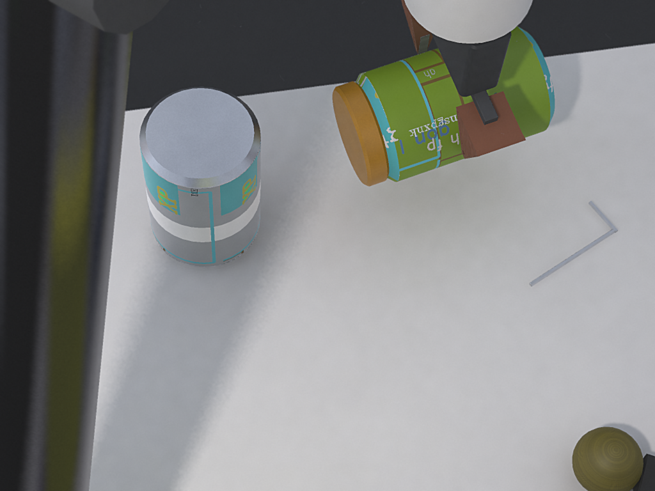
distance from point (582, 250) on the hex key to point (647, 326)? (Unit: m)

0.068 m or so.

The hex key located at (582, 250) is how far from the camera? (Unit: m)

0.894 m or so.

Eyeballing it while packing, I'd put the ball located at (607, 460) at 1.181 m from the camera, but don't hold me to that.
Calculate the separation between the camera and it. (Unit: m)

About 0.781 m from the camera.

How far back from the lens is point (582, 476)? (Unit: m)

0.792 m.

